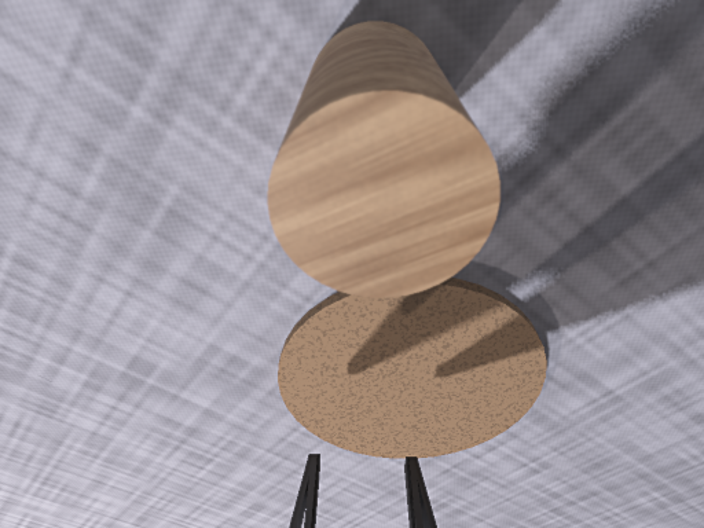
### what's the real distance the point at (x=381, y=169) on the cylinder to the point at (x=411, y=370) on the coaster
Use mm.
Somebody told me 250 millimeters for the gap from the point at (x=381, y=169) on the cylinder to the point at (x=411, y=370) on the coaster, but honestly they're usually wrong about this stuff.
102

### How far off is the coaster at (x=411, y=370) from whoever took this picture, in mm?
141

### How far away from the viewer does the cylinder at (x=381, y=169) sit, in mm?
51

